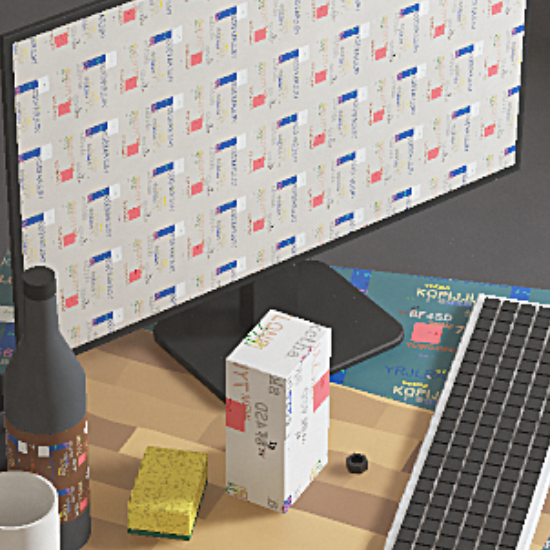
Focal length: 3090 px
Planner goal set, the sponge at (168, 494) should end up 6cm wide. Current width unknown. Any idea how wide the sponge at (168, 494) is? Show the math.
Distance from the camera: about 292.5 cm
Opposite edges: (133, 489), (200, 497)
Size in the image = sqrt((200 - 133)^2 + (497 - 489)^2) = 67 px
Real size = distance from the camera * size in the image / focal length = 292.5 * 67 / 3090 = 6.3 cm
